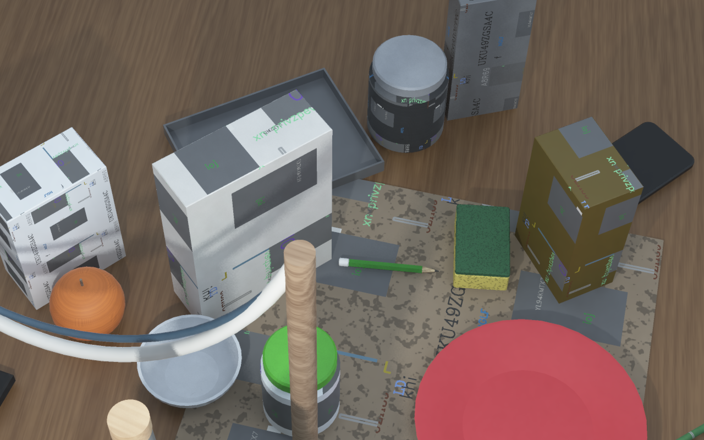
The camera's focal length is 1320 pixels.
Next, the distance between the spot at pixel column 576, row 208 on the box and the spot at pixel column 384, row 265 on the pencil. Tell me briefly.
Just about 0.23 meters.
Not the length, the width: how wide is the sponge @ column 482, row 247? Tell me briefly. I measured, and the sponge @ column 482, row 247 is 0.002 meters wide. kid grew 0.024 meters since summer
0.002 meters can't be right. It looks like about 0.06 meters.
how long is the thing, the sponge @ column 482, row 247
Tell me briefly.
That's around 0.09 meters.
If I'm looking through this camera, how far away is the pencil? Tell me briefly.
It's 1.36 meters away.
